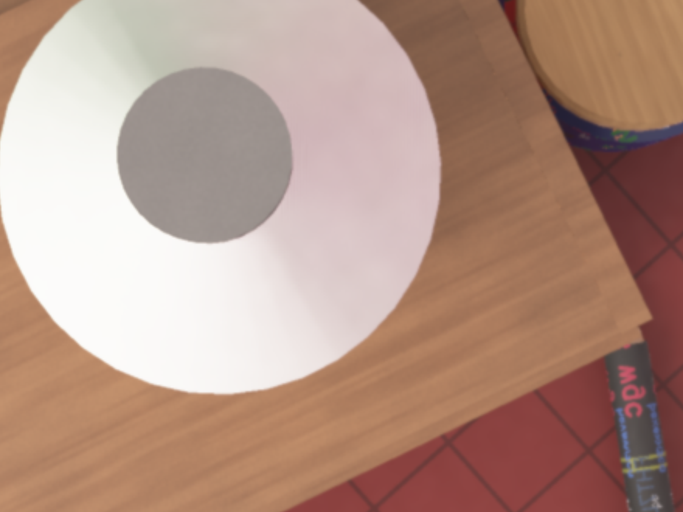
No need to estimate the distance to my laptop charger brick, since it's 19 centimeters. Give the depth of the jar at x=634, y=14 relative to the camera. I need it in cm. 90.3
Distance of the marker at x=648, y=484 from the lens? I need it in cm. 98.4
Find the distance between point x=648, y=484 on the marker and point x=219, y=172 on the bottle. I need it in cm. 54.4
